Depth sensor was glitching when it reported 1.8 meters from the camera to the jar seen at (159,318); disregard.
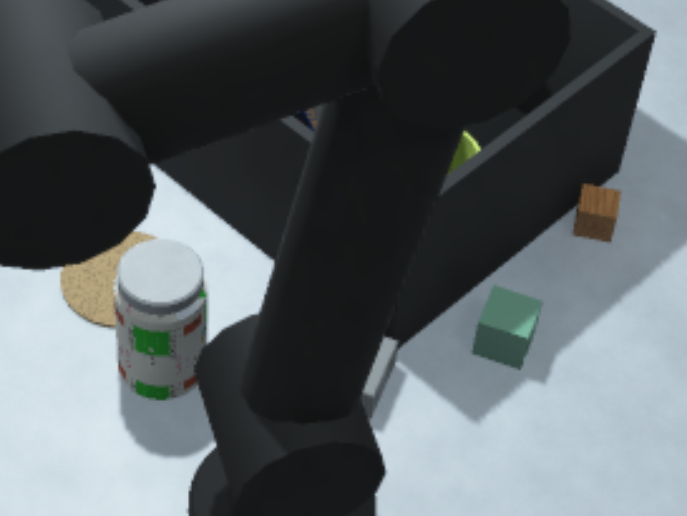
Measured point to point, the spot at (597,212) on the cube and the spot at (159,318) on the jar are 0.41 meters apart.
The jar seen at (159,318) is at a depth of 1.33 meters.
